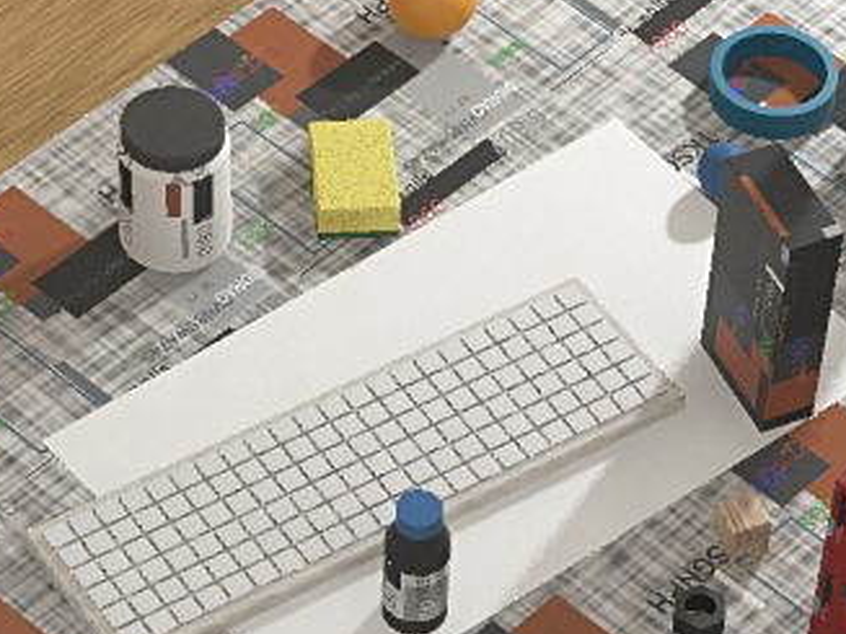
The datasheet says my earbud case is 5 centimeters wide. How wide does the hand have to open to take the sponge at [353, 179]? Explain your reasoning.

Distance from the camera: about 271.5 cm
Edges: (312, 181), (395, 177)
Span in the image = sqrt((395 - 312)^2 + (181 - 177)^2) = 83 px
Focal length: about 3940 px
Actual span = distance from the camera * span in the image / focal length = 271.5 * 83 / 3940 = 5.7 cm
